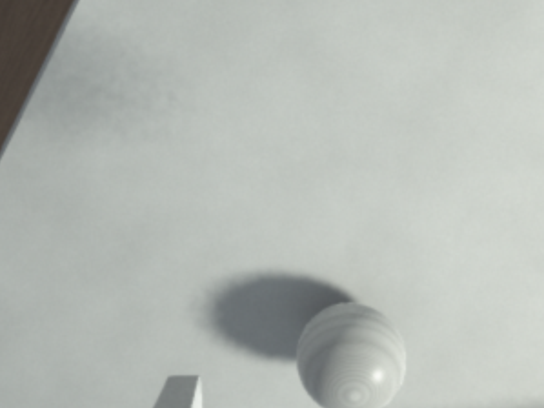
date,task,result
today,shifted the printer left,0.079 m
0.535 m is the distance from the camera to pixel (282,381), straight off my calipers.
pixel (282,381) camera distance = 0.535 m
